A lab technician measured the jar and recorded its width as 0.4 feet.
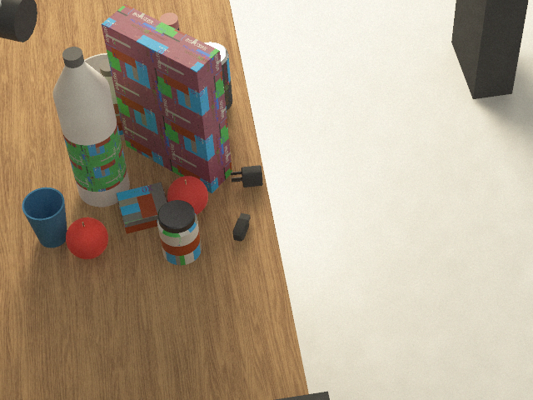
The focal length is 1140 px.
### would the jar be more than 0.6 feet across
no

